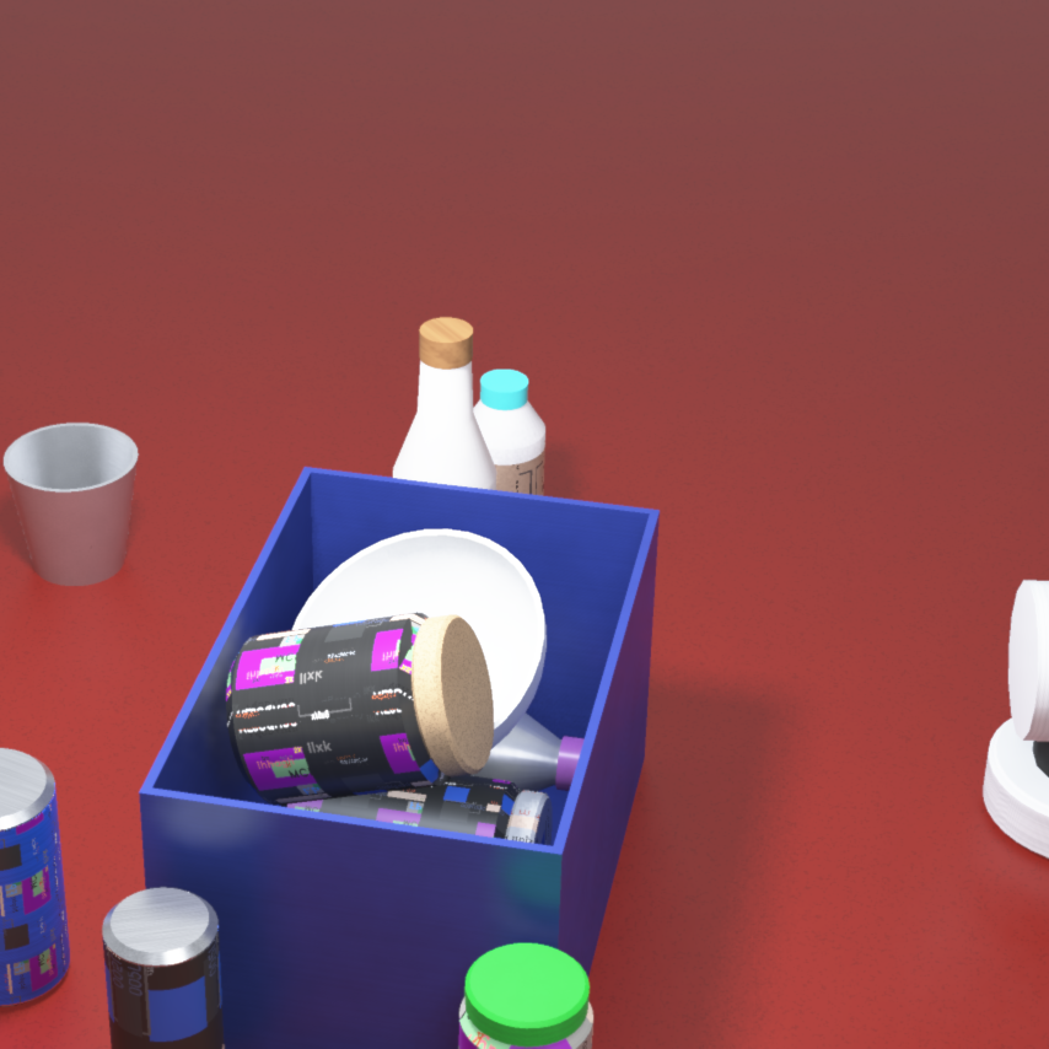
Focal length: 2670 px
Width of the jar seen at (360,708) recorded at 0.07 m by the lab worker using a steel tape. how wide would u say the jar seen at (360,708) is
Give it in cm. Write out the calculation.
True span ~ 7.0 cm (as stated)
No estimate is needed, so the answer is 7.0 cm.
